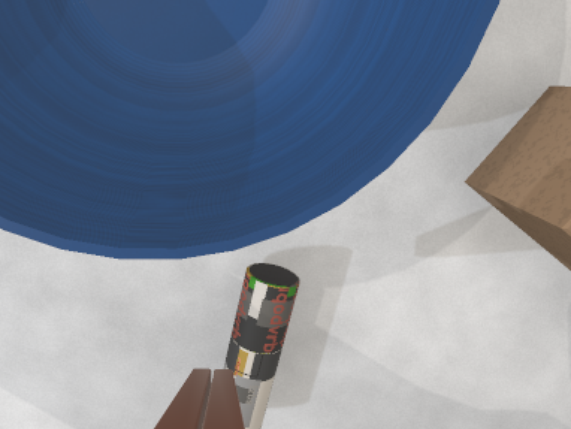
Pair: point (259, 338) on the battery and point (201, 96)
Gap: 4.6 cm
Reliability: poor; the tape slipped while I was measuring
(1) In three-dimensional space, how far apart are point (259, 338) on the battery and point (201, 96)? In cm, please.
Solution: 9 cm
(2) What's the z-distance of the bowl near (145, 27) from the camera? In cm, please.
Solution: 15.6 cm
